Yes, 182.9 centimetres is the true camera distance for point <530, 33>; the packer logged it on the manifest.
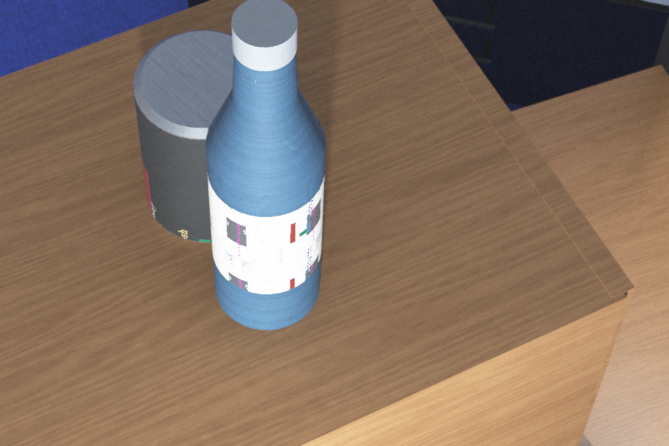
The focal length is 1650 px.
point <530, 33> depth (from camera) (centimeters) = 182.9
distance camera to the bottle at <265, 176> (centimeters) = 66.3
